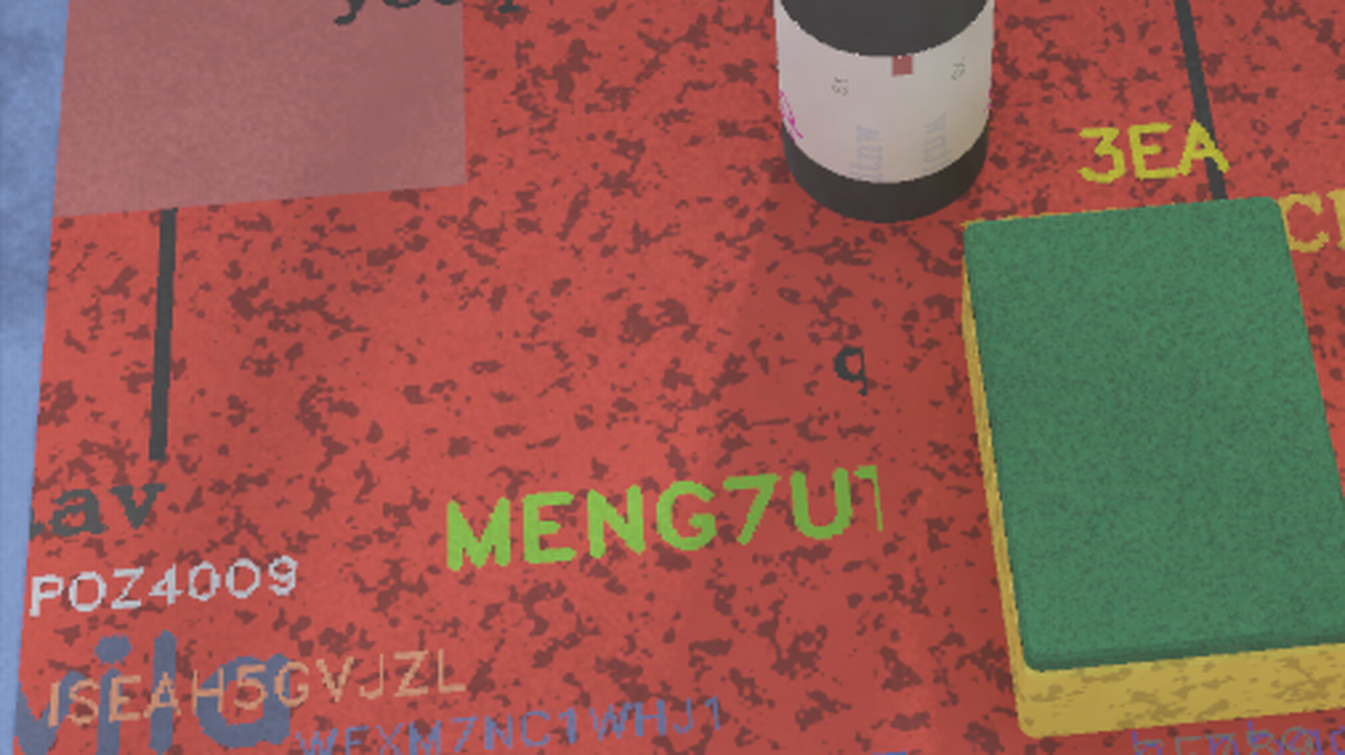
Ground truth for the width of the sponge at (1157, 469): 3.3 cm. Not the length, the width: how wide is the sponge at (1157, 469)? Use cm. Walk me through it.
True size = 3.3 cm (your figure)
Answer: 3.3 cm
